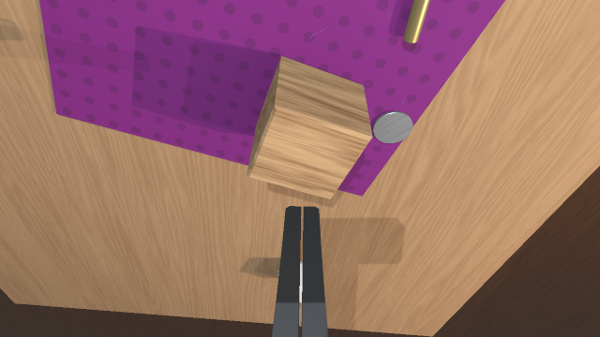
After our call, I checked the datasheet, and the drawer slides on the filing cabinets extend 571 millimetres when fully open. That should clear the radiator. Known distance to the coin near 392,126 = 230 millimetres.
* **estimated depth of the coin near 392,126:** 230 millimetres
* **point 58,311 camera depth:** 2316 millimetres
